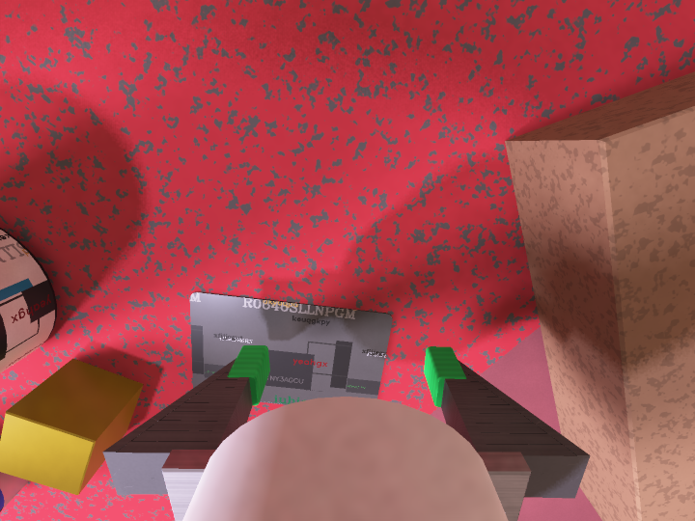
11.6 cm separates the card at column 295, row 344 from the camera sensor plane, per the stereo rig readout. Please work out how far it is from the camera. 11.6 cm
